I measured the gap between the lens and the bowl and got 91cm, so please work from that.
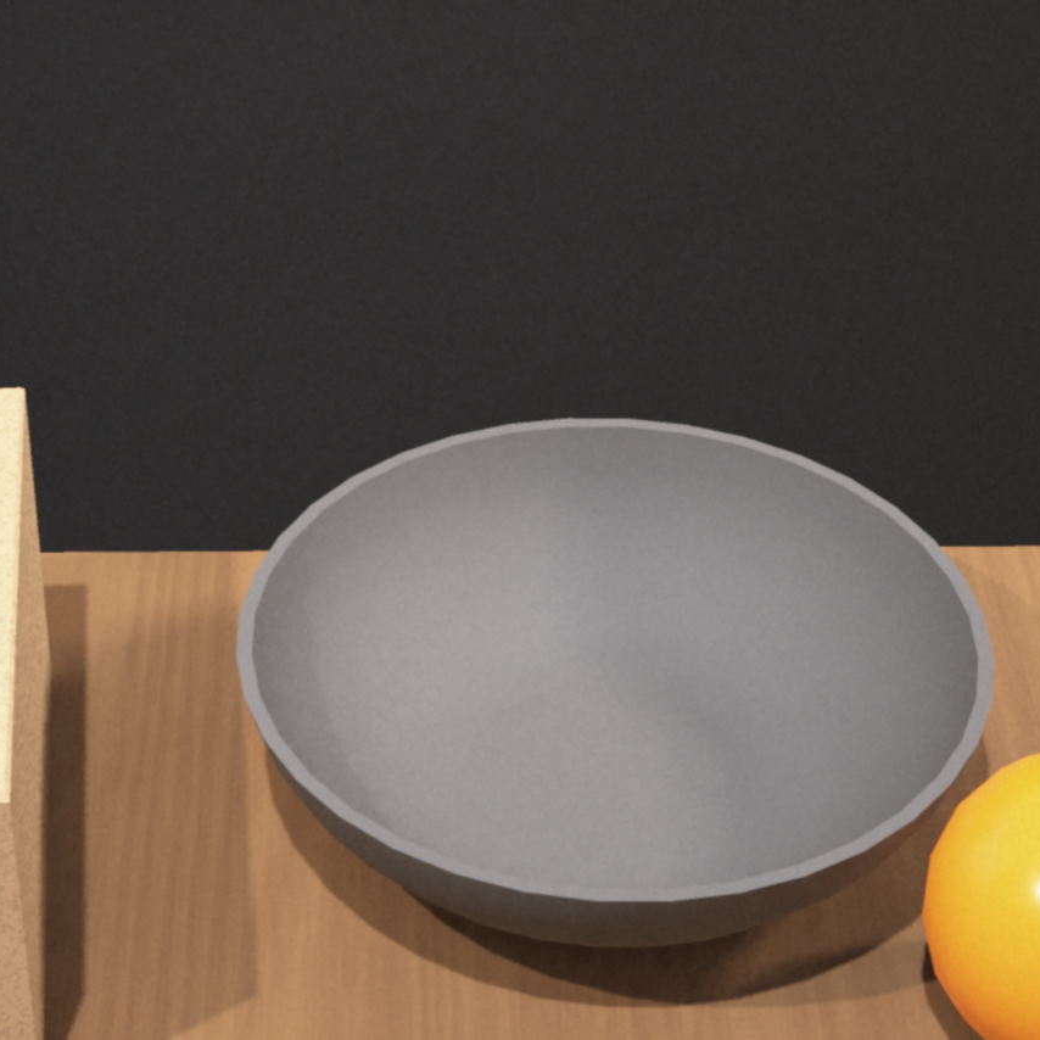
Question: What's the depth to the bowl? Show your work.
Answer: Distance from the camera = 91.0 cm (your figure)
There's nothing to calculate: the depth is 91.0 cm.
